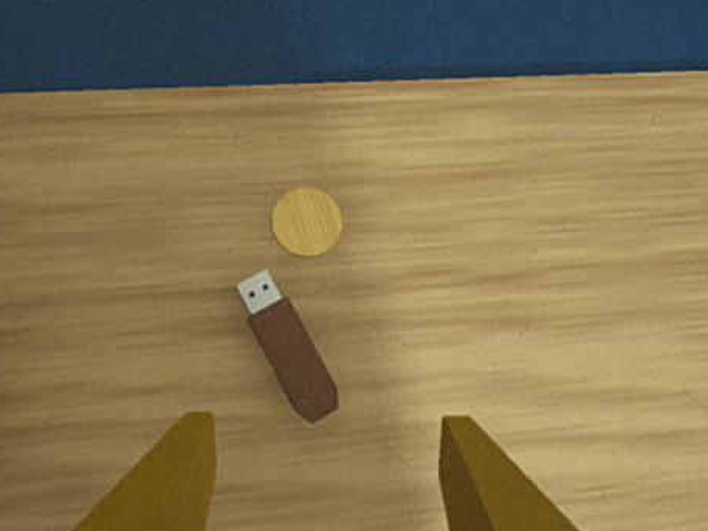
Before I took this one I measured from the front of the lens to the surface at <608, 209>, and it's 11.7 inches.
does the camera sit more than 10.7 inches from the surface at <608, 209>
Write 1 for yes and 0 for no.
1
